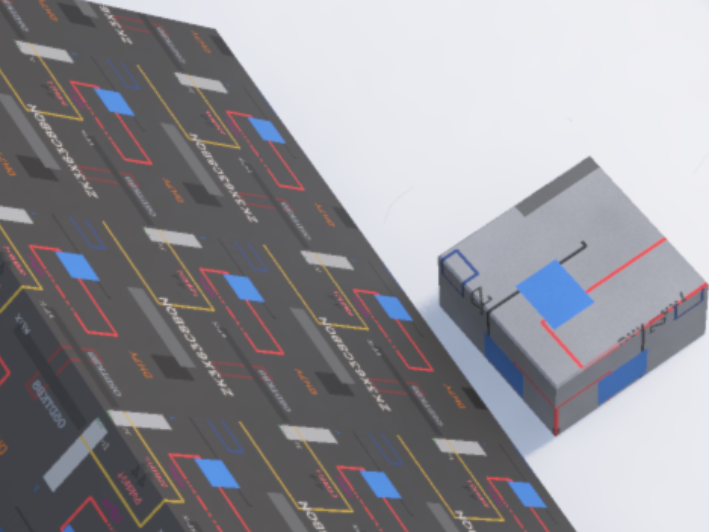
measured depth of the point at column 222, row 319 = 48 in
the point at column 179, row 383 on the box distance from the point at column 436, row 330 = 8 in
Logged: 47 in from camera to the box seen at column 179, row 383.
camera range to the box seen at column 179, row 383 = 47 in
